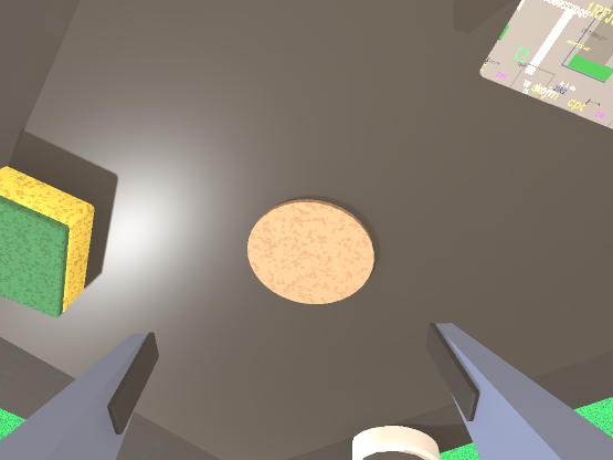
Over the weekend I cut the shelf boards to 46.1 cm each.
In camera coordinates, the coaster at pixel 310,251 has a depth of 23.8 cm.
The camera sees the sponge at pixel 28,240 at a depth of 22.3 cm.
